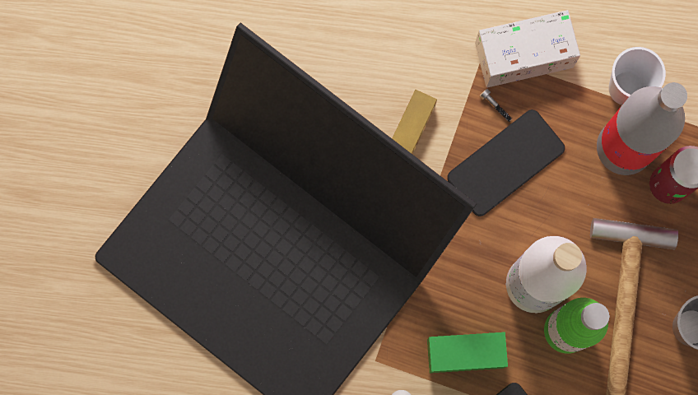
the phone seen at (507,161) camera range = 1.96 m.
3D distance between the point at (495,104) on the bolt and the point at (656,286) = 0.32 m.
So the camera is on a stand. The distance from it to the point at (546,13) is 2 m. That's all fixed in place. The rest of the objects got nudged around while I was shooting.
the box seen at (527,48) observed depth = 1.92 m.
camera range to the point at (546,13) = 2 m.
